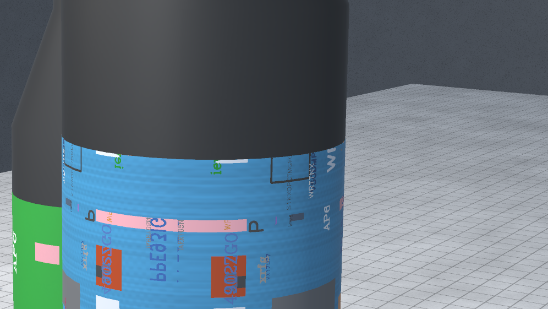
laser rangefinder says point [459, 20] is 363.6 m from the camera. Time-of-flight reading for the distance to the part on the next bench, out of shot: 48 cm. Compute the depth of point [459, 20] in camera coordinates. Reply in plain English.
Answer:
It looks closer to 363.6 cm, so I'd double-check that 363.6 m.
